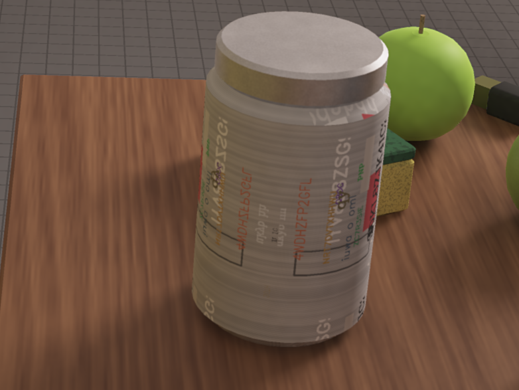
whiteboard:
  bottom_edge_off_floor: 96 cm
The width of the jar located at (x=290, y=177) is 7 cm.
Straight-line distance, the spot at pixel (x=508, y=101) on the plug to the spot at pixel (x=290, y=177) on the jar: 29 cm.
